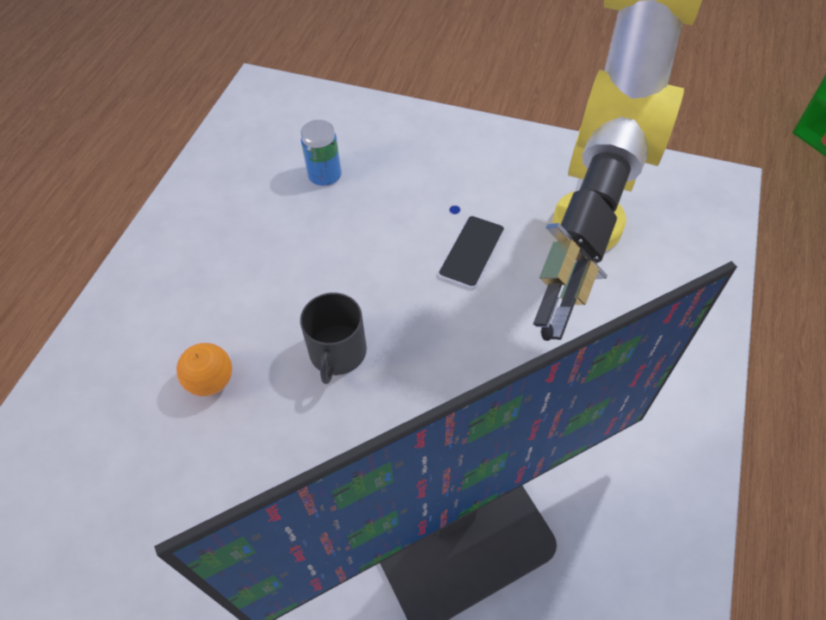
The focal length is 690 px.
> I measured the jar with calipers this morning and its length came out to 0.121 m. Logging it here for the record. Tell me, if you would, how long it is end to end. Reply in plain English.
0.121 m.
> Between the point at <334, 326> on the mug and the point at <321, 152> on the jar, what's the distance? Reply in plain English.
It comes to 0.328 m.
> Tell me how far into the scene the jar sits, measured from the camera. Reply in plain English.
The depth is 1.247 m.
